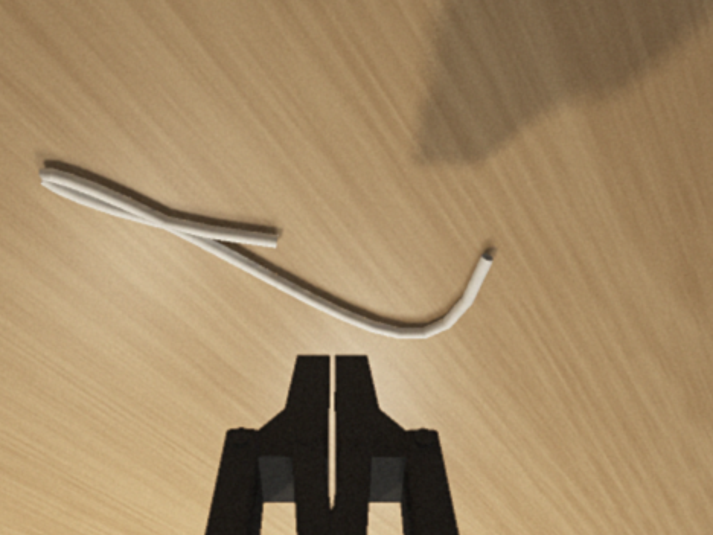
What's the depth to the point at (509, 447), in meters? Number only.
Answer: 0.275
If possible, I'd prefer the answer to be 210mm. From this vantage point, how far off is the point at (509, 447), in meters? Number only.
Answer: 0.275
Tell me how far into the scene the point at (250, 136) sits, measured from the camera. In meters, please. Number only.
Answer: 0.165
